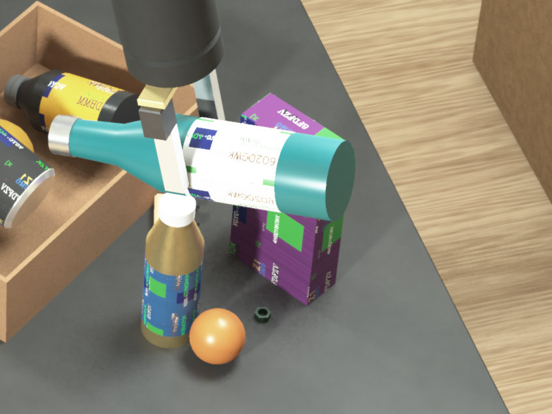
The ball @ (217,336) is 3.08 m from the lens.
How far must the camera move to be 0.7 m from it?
2.38 m
